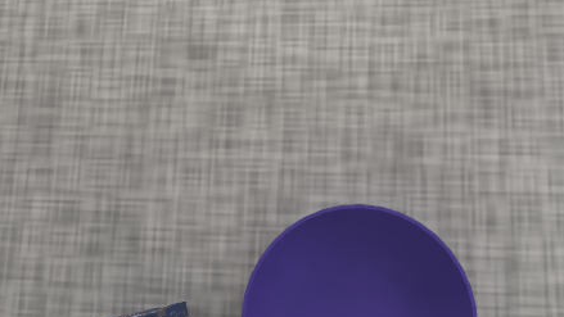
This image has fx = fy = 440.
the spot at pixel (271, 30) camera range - 42.4 centimetres
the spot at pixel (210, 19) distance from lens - 43.6 centimetres
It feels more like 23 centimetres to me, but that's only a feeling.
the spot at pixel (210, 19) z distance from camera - 43.6 centimetres
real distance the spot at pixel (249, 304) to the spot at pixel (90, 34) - 30.2 centimetres
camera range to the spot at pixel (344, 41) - 41 centimetres
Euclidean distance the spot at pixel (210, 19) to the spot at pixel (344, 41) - 13 centimetres
